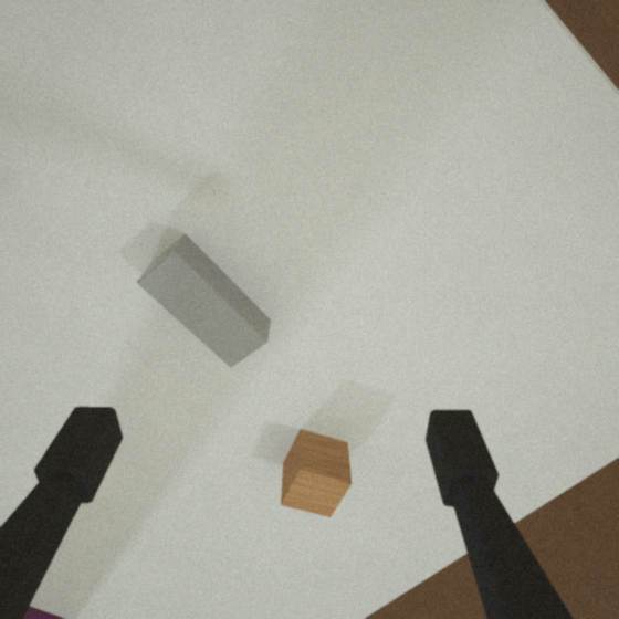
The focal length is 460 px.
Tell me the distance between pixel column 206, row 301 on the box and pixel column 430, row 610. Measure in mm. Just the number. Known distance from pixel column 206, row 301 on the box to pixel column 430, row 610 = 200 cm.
2000
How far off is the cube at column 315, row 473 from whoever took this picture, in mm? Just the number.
233
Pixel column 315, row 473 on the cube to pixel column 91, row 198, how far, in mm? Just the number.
165
